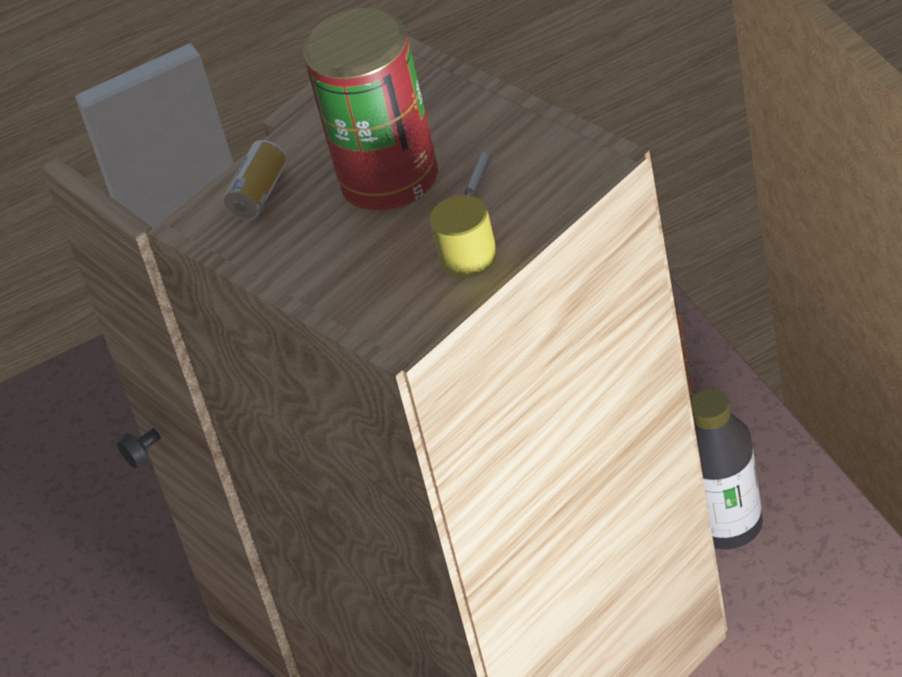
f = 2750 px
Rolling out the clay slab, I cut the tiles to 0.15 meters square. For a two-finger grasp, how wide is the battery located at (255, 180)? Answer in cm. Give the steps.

Depth ≈ 179.2 cm
Opposite edges: (237, 170), (271, 189)
Span in the image = √((271 - 237)² + (189 - 170)²) = 39 px
Actual span = depth · span in the image / focal length = 179.2 · 39 / 2750 = 2.5 cm
